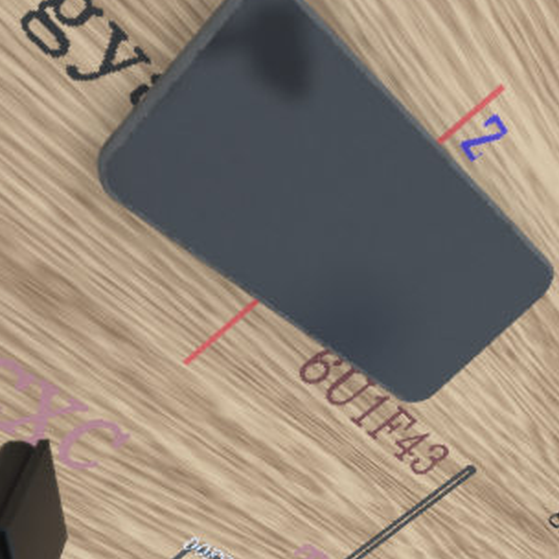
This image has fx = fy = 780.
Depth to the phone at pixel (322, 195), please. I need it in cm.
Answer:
23.3 cm.
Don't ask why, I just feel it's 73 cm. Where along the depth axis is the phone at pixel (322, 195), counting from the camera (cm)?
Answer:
23.3 cm.
